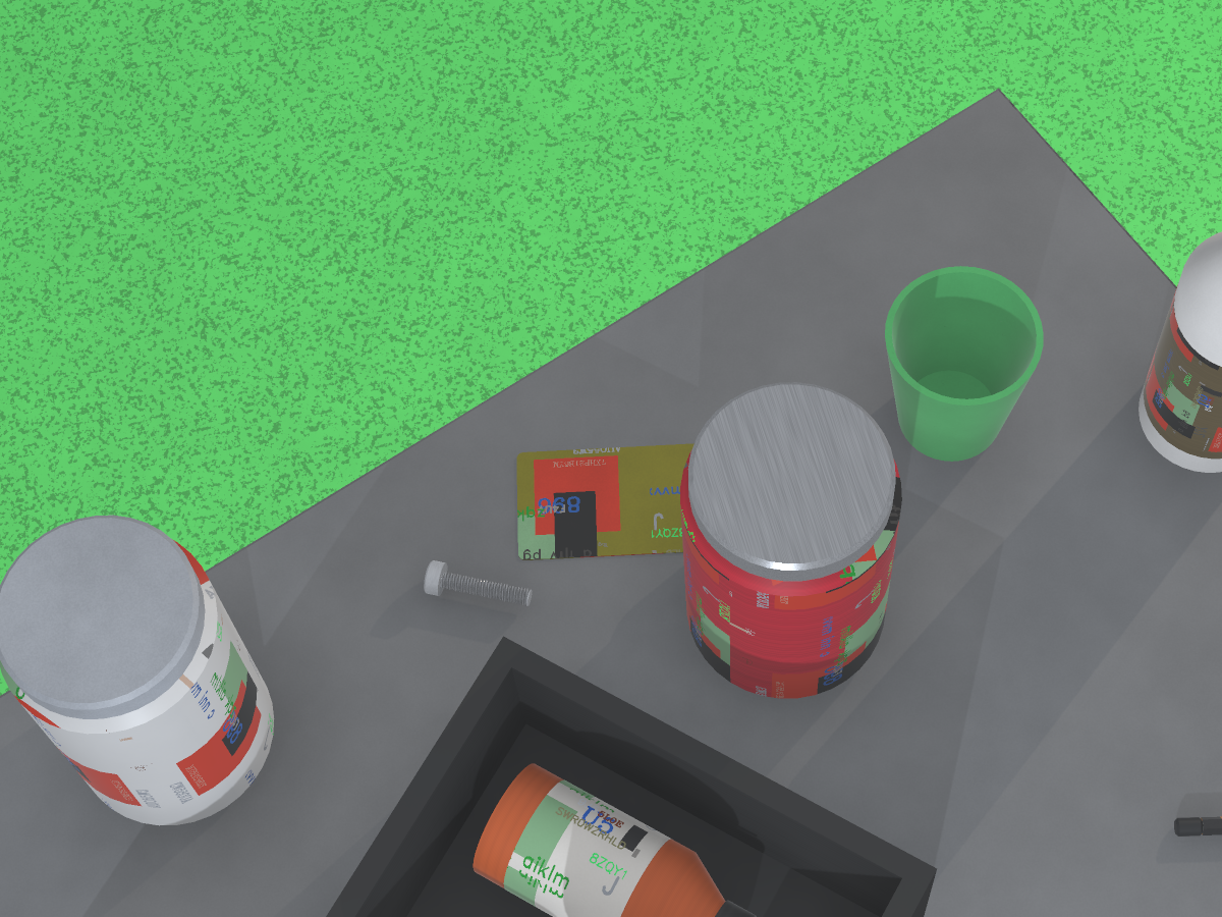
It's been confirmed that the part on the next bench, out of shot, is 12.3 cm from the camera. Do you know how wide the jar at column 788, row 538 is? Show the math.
Depth ≈ 94.0 cm
Endpoints: (682, 540), (895, 540)
Apparent size = 895 - 682 = 213 px
Focal length ≈ 2370 px
Real size = depth · apparent size / focal length = 94.0 · 213 / 2370 = 8.4 cm
